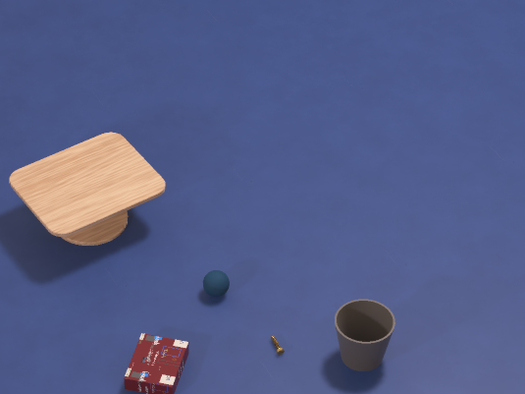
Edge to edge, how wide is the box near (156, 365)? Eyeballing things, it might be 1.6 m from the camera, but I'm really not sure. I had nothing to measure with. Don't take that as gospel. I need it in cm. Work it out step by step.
Distance ~ 241.4 cm
Endpoints: (132, 356), (180, 374)
Span in the image = sqrt((180 - 132)**2 + (374 - 356)**2) = 51 px
Focal length ~ 1660 px
Actual span = distance * span in the image / focal length = 241.4 * 51 / 1660 = 7.4 cm
